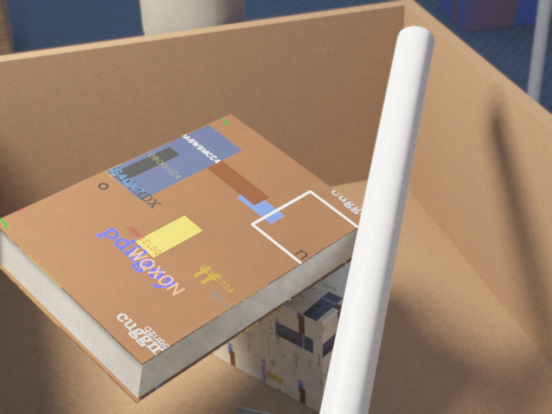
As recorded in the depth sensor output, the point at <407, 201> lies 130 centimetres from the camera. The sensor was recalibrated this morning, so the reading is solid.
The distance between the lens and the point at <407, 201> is 130 centimetres.
